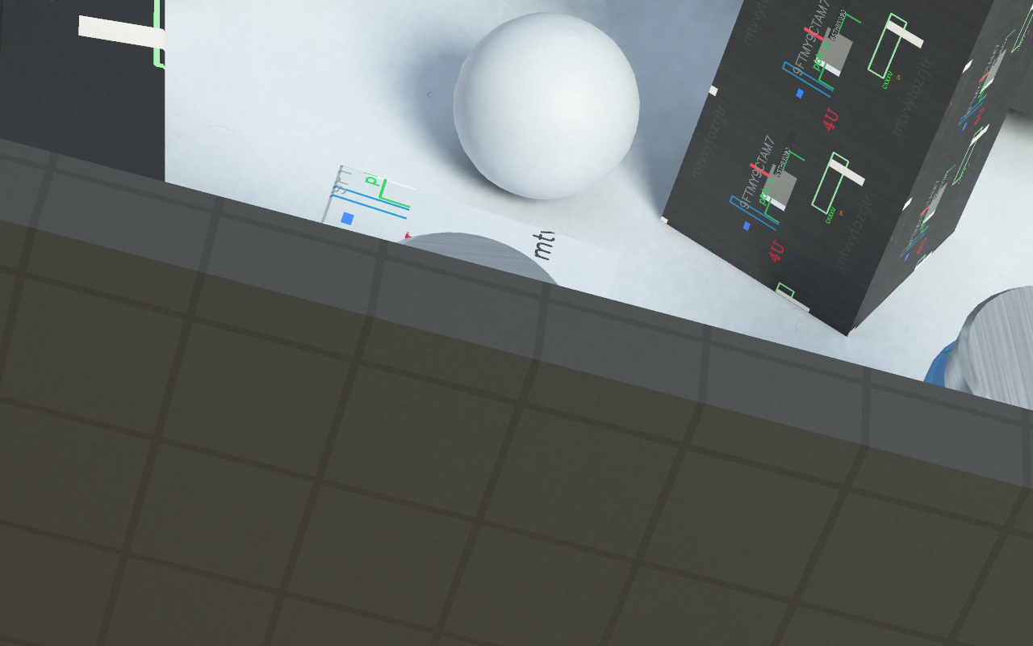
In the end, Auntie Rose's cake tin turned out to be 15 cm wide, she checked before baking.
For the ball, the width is 5.6 cm.
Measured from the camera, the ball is 106.7 cm away.
